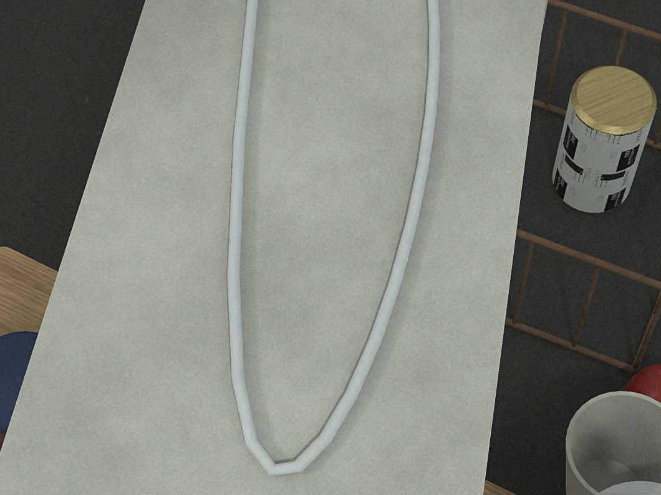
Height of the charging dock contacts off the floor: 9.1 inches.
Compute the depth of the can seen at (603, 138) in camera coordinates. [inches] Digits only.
40.6
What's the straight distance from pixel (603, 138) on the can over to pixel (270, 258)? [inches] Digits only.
24.1
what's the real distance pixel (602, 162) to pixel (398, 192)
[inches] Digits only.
23.9
